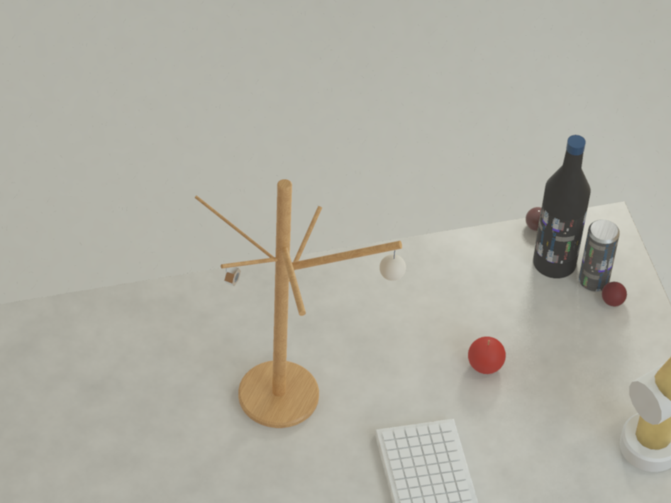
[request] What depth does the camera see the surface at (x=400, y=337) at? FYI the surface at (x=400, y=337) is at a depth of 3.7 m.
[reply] Depth: 3.7 m.
